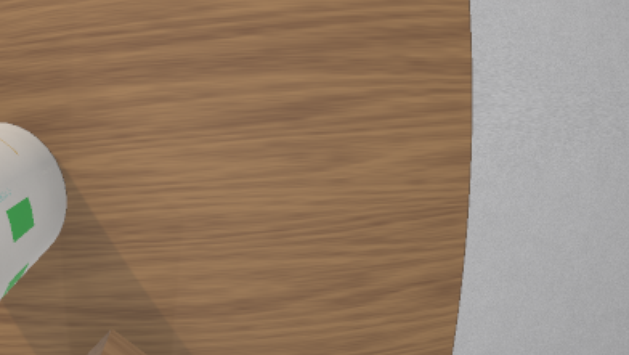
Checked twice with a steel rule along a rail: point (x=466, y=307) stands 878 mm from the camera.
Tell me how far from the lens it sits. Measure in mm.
878 mm
